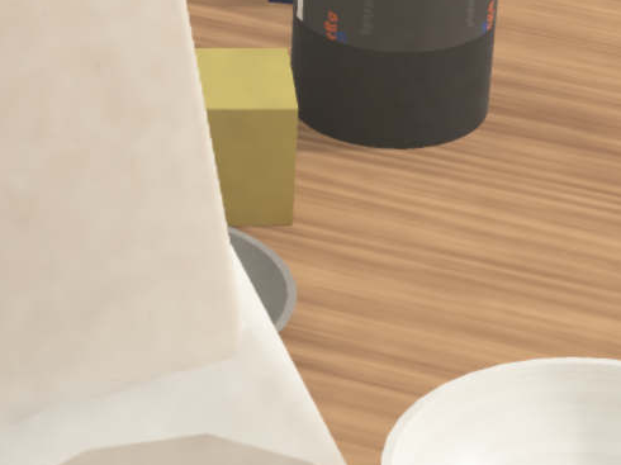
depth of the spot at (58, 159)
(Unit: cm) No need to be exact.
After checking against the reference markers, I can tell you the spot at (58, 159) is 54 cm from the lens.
54 cm
